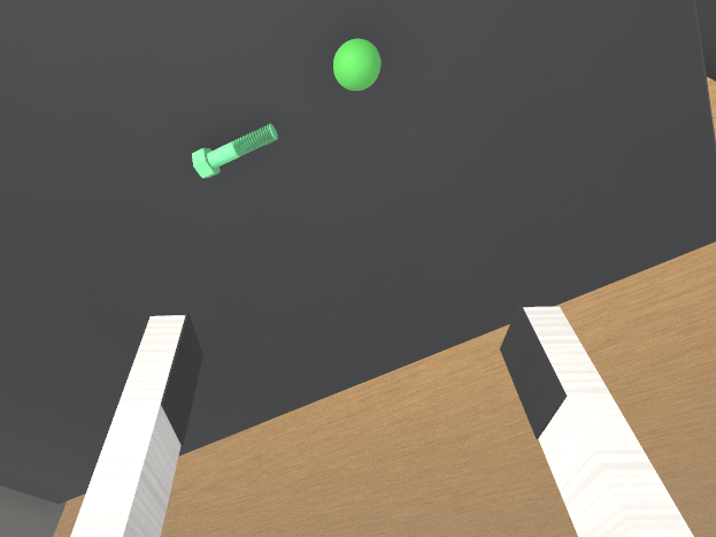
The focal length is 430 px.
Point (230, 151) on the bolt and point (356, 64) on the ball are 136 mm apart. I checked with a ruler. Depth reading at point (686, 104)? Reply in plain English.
The depth is 418 mm.

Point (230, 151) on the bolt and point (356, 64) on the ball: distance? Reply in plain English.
136 mm

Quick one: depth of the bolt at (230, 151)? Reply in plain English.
382 mm from the camera.

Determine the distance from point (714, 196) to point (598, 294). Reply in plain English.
I get 1644 mm.

